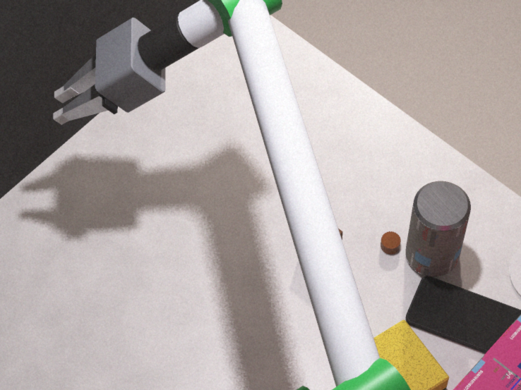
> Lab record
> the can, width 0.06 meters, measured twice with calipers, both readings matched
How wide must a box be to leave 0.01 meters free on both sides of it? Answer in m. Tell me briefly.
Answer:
That comes to 0.08 meters.
